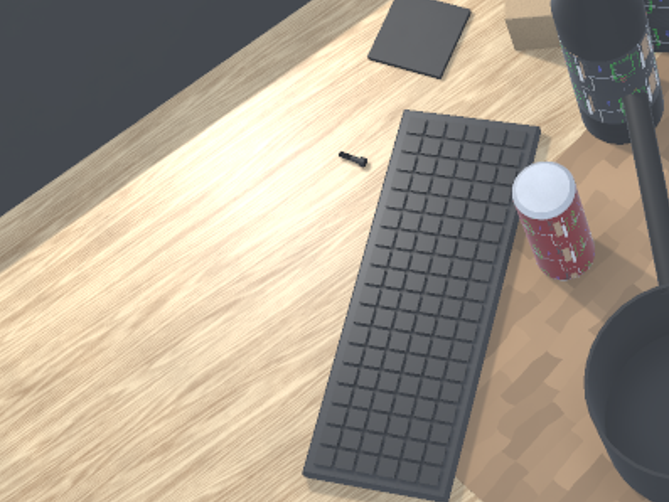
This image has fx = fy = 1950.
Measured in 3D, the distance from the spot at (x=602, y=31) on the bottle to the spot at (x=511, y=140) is 0.7ft.
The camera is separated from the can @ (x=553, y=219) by 5.2ft.
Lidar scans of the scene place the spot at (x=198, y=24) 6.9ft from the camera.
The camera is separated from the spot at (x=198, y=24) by 6.9ft.
